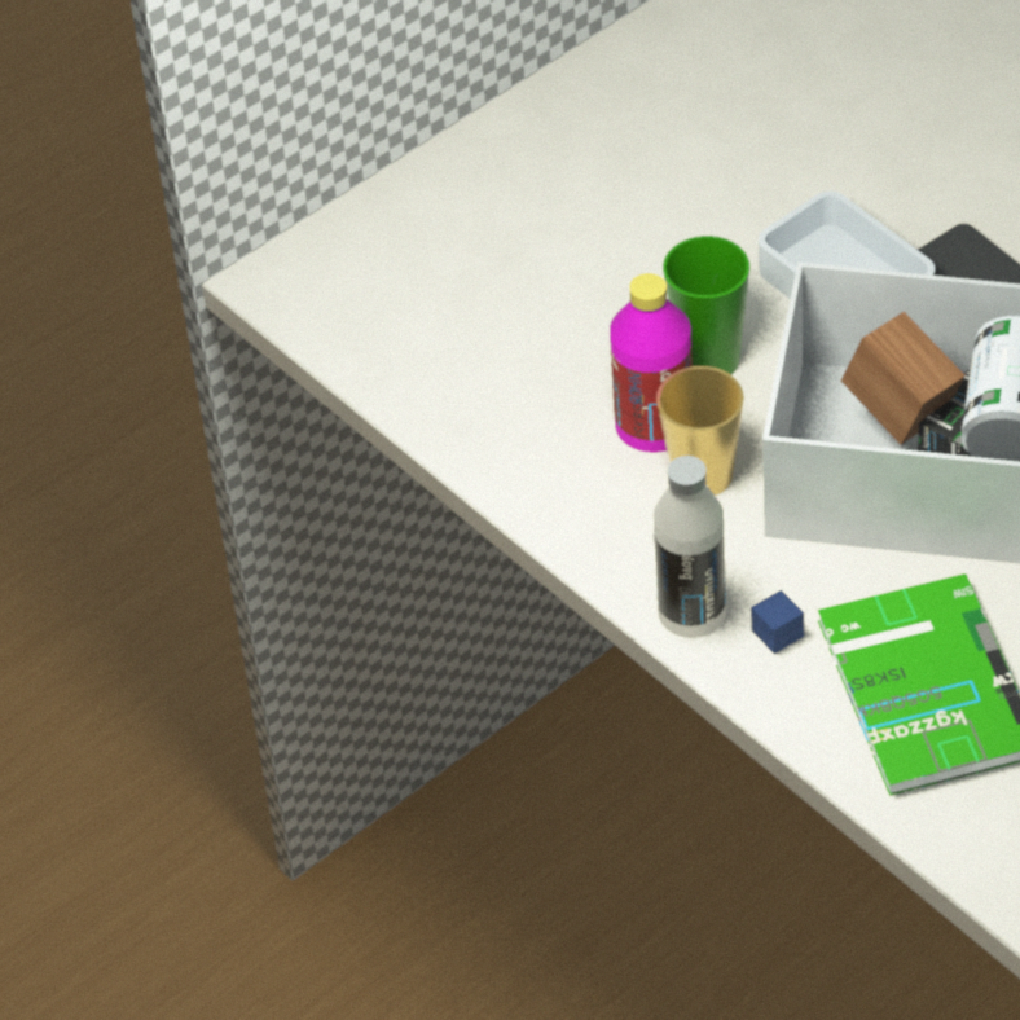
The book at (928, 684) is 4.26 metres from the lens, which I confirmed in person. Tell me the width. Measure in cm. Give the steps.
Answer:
Distance from the camera ≈ 426.0 cm, as given
Edge pixels: (856, 713), (1001, 653)
Span in pixels = √((1001 - 856)² + (713 - 653)²) = 157 px
Focal length ≈ 4060 px
Physical span = distance from the camera · span in pixels / focal length = 426.0 · 157 / 4060 = 16.5 cm
